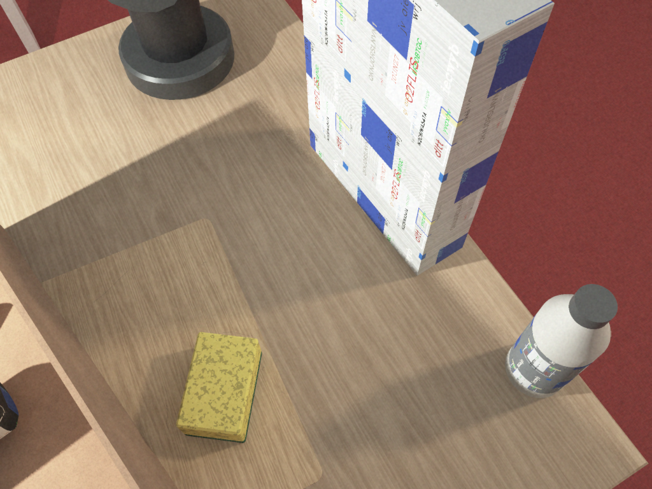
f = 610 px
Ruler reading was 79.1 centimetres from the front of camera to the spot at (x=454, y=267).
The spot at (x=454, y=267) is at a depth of 79.1 centimetres.
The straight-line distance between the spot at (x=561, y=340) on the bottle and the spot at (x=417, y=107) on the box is 26.1 centimetres.
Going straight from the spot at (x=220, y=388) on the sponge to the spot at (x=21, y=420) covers 23.8 centimetres.
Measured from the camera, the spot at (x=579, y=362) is 59.4 centimetres away.
